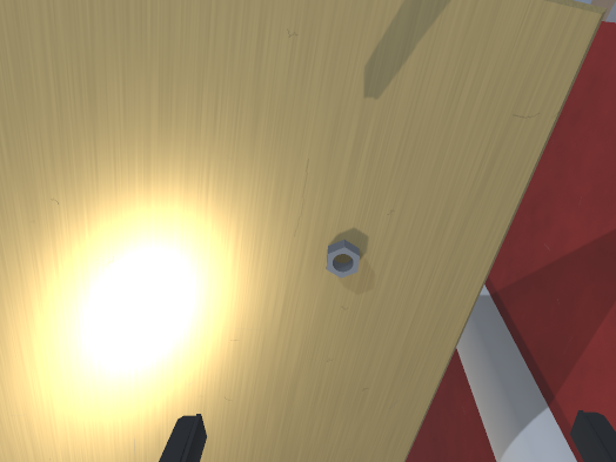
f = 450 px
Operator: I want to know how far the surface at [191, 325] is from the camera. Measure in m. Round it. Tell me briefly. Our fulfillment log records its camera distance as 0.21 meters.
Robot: 0.21 meters from the camera.
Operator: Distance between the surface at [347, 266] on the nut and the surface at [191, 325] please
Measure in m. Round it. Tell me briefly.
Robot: 0.08 meters
